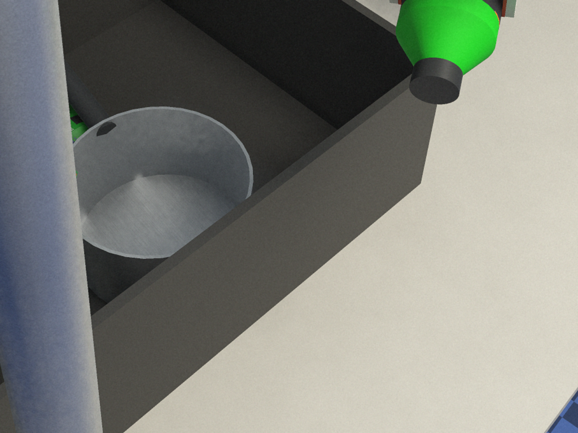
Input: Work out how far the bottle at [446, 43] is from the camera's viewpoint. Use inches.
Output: I'd say 22.2 in.
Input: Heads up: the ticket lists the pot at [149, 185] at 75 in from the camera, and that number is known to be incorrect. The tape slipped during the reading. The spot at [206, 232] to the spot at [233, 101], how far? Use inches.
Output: Somewhere around 13.4 in.
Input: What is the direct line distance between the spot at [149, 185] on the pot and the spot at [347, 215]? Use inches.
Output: Somewhere around 8.1 in.
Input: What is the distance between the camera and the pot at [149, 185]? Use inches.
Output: Its depth is about 37.3 in.
